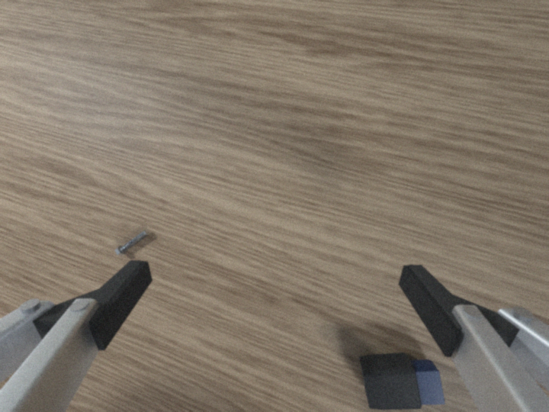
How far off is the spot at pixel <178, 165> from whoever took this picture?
162 mm
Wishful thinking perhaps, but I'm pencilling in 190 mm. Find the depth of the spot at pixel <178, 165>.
162 mm
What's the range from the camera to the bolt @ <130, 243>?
164 mm
